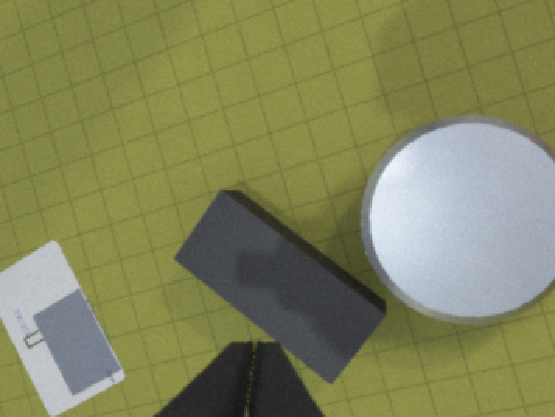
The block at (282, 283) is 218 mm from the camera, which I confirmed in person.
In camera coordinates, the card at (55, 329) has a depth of 276 mm.
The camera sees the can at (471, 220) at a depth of 193 mm.
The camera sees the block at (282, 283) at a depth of 218 mm.
